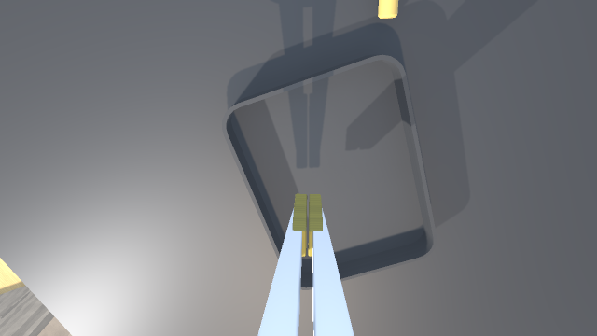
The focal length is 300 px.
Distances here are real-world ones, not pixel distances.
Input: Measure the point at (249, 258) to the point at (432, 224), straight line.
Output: About 12 cm.
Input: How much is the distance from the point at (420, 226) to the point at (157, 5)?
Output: About 19.7 cm.
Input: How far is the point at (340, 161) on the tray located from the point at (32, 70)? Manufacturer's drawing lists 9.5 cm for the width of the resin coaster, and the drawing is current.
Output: About 17.4 cm.
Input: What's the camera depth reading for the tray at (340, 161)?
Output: About 17.8 cm.
